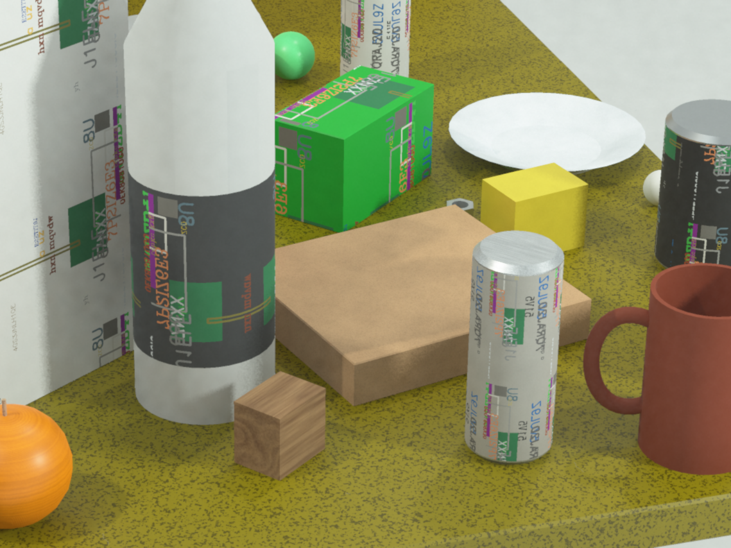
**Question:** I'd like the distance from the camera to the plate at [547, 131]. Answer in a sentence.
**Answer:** It's 1.78 m away.

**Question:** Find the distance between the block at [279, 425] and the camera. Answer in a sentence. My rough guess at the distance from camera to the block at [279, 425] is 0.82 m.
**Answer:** It's 1.31 m away.

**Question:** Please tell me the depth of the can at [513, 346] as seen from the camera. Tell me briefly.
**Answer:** About 1.31 m.

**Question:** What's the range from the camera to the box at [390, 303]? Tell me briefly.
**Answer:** Depth: 1.46 m.

